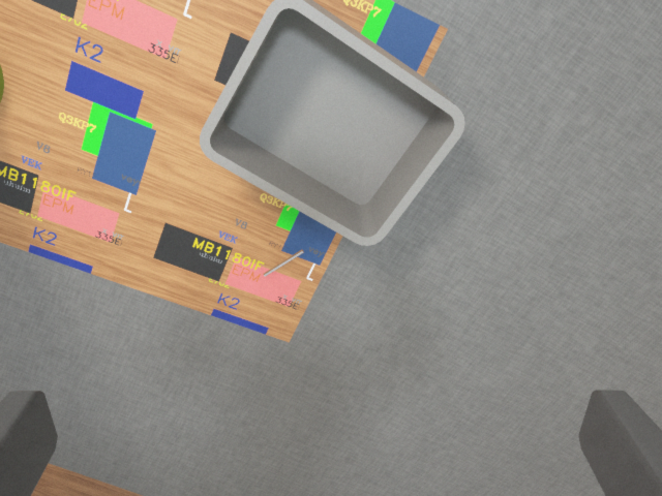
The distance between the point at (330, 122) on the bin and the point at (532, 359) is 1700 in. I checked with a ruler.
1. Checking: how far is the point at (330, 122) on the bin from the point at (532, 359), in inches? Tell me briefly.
That 1700 in doesn't fit this picture. I'd estimate 12.6 in.
